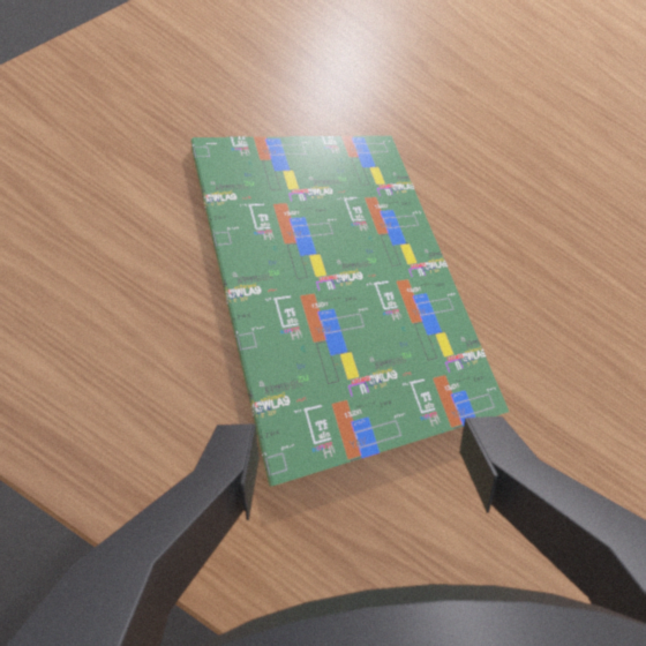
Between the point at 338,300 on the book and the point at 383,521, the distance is 12.3cm.
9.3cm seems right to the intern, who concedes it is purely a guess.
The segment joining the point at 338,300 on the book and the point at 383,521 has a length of 12.3cm.
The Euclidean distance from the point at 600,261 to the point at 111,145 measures 37.2cm.
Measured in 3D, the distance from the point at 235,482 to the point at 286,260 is 17.3cm.
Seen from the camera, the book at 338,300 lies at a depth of 24.5cm.
